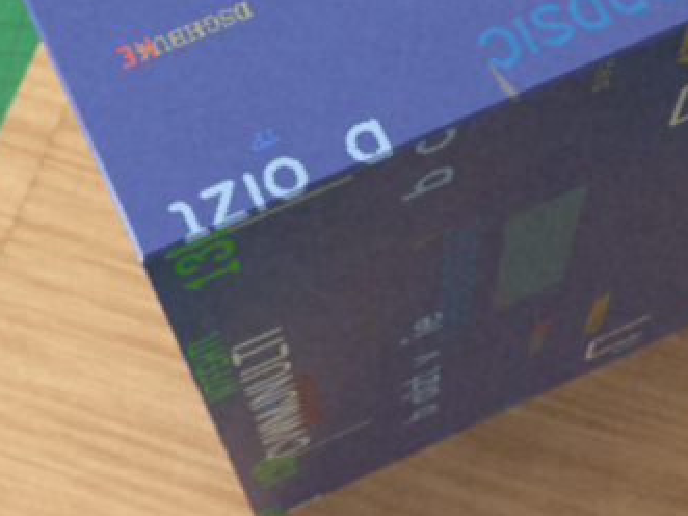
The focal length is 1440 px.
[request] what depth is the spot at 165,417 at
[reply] 427 millimeters
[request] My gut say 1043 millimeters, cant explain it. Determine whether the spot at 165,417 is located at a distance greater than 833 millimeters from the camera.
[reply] nope
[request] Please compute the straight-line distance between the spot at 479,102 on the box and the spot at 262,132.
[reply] 36 millimeters
